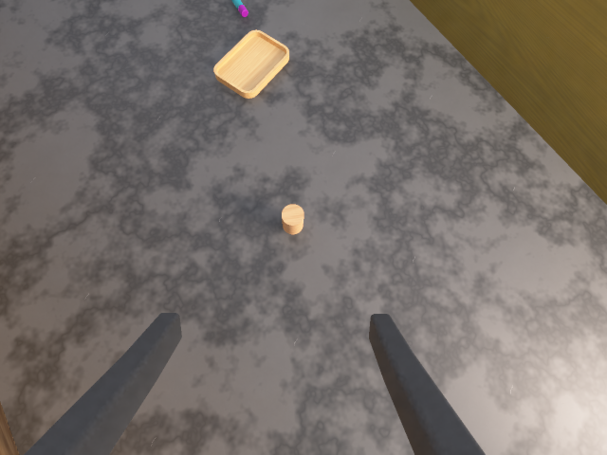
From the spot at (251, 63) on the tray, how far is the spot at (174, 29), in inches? 5.7 in
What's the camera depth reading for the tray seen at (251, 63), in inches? 19 in
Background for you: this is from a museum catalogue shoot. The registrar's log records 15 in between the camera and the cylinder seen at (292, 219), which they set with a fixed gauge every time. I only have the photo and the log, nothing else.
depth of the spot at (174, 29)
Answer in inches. 20.2 in
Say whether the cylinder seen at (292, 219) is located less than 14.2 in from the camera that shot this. no
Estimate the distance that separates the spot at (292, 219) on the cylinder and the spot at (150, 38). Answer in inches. 15.8 in
